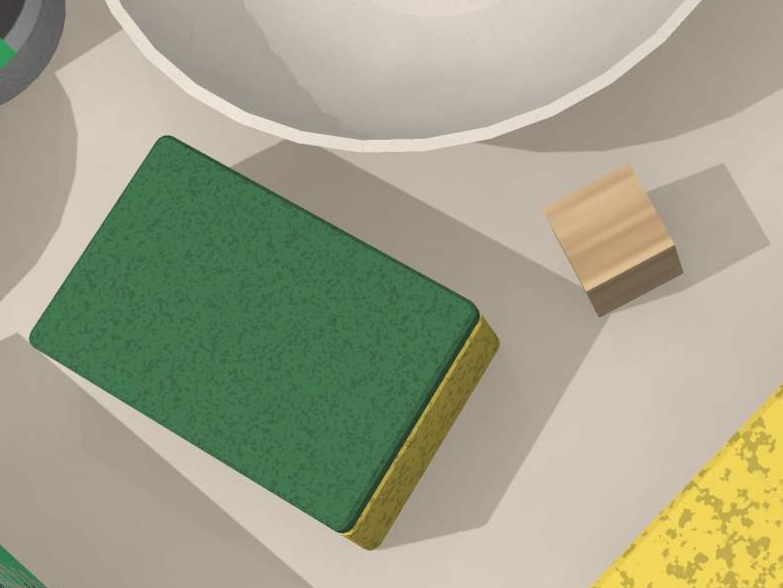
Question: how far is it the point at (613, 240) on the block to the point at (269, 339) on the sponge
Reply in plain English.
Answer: It's about 8.2cm.

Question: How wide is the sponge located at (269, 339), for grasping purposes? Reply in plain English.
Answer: 5.9cm

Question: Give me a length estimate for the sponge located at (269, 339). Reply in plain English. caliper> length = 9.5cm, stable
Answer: It's 9.5cm long.

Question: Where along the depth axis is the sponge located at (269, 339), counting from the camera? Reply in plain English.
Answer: That's 43.6cm.

